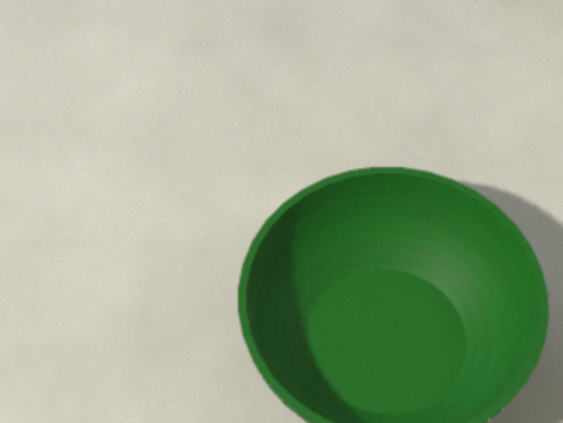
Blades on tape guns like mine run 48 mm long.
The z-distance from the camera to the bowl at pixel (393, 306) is 902 mm.
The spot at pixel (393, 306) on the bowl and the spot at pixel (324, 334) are 28 mm apart.
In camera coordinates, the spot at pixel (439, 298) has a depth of 904 mm.
